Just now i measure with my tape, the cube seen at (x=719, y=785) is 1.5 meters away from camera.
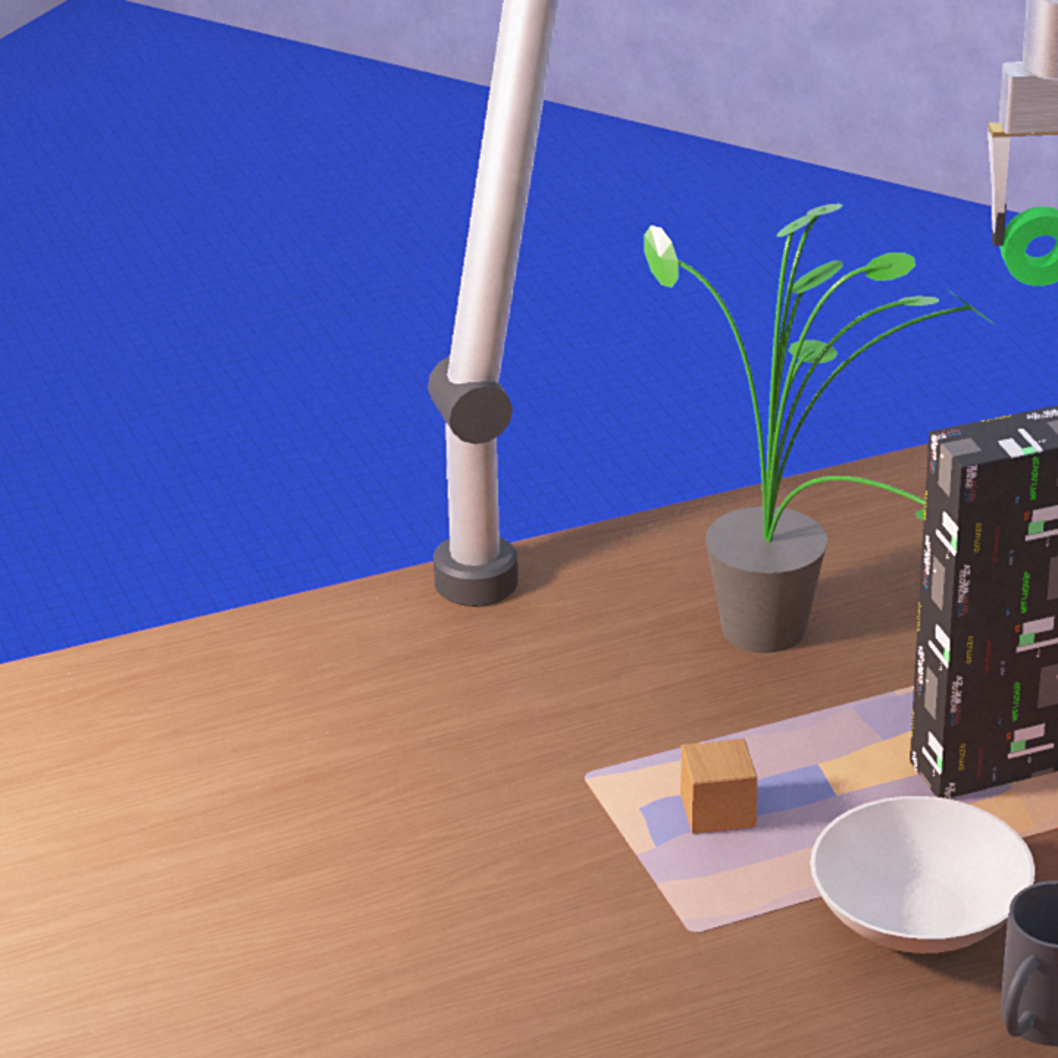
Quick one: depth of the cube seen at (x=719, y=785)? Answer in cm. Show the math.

Distance from the camera = 150.0 cm (from the question)
No estimate is needed, so the answer is 150.0 cm.
